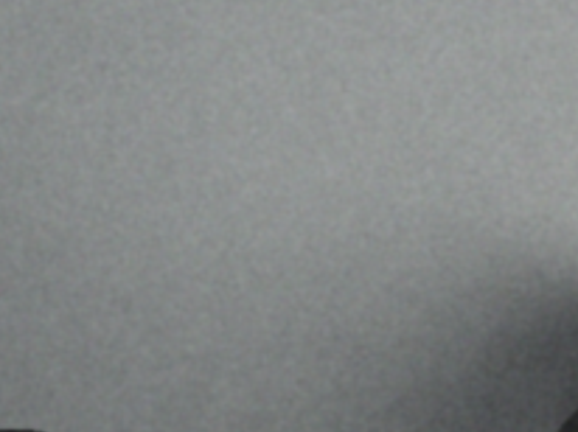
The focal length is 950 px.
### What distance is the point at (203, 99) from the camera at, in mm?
about 210 mm

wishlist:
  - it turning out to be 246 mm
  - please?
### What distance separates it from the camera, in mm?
about 210 mm

